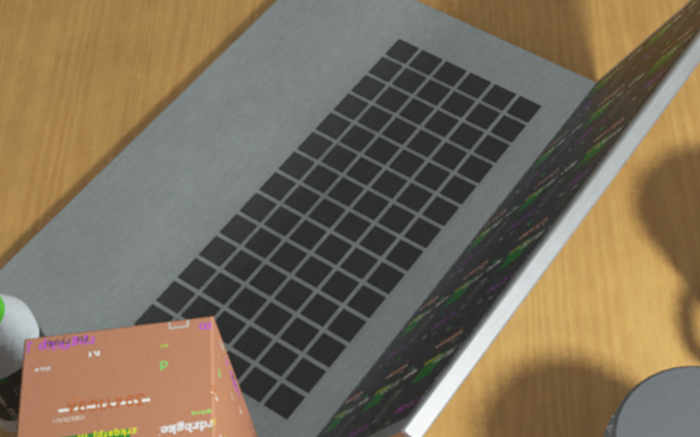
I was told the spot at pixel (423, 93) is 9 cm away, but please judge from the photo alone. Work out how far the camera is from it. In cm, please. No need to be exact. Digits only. 80
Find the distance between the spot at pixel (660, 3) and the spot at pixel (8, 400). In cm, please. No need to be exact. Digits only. 50
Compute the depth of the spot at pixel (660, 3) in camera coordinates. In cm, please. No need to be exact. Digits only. 84
